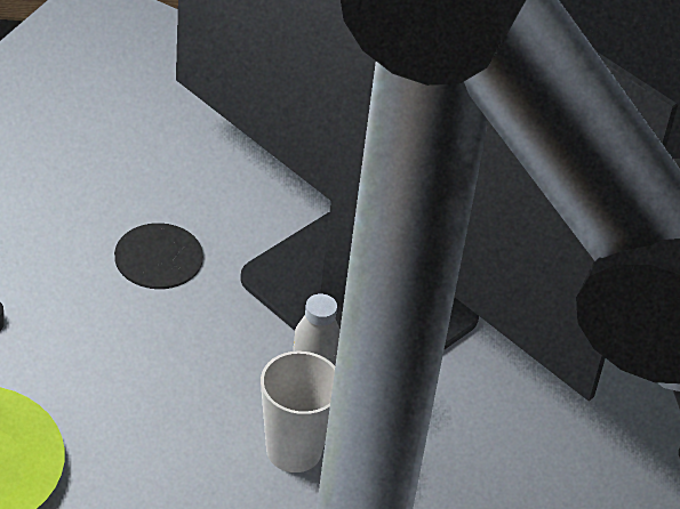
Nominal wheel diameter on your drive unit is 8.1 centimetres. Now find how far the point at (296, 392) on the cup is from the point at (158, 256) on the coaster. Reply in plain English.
Roughly 27.2 centimetres.
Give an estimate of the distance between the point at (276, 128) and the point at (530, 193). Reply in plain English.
About 35.7 centimetres apart.
